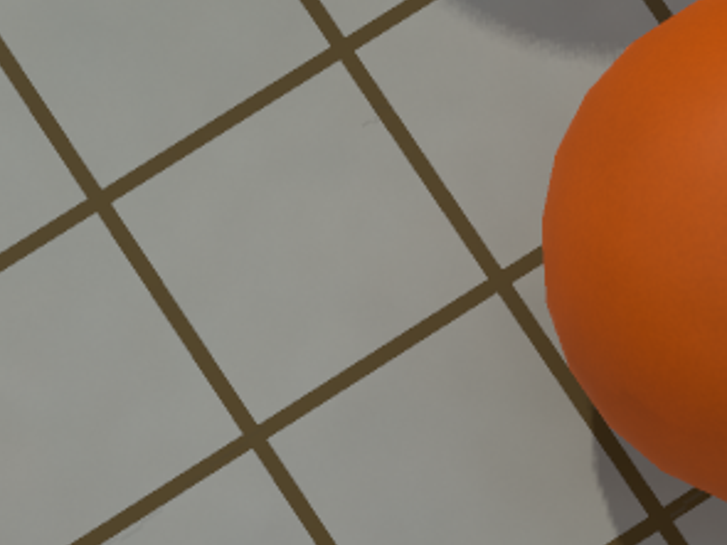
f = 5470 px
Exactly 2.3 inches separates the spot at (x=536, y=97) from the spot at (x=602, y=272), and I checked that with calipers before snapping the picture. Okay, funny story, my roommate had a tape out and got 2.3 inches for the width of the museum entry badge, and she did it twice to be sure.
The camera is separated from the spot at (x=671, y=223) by 24.1 inches.
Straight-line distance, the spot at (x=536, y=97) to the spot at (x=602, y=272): 2.3 inches.
